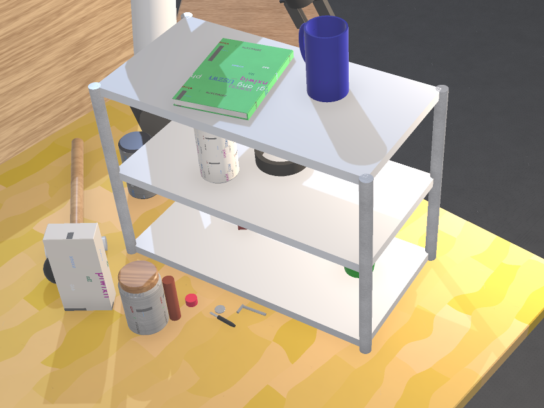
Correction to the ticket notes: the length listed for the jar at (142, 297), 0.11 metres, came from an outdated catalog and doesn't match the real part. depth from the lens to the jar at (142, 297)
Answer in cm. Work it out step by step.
Physical size ≈ 12.6 cm
Edge pixels: (134, 262), (152, 333)
Size in pixels = √((152 − 134)² + (333 − 262)²) = 73 px
Focal length ≈ 930 px
Depth = focal length × physical size / size in pixels = 930 × 12.6 / 73 = 160.5 cm
